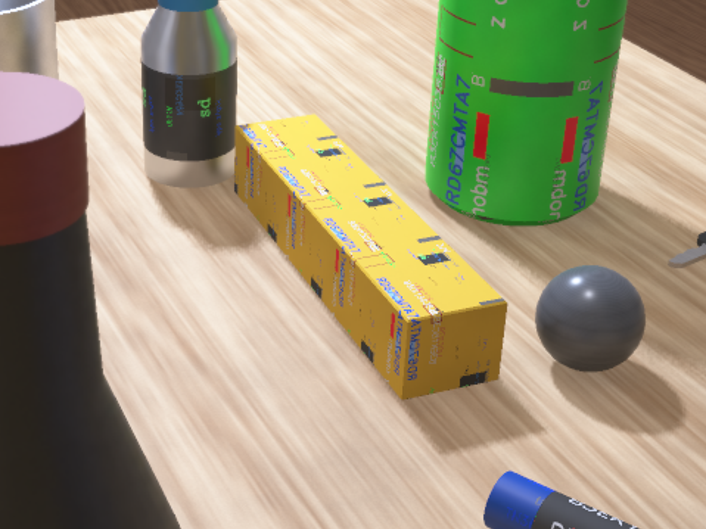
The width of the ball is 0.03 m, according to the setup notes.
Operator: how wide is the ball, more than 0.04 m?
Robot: no
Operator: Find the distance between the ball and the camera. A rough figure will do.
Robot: 0.39 m.
